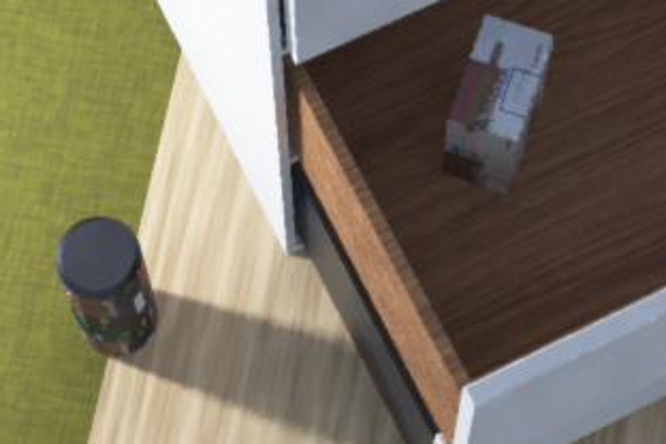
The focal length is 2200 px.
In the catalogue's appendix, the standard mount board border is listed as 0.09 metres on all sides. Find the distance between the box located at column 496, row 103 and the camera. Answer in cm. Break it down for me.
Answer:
True span ≈ 4.6 cm
Edge pixels: (457, 90), (534, 116)
Span in the image = √((534 − 457)² + (116 − 90)²) = 81 px
Depth = focal length × true span ÷ span in the image = 2200 × 4.6 ÷ 81 = 124.9 cm
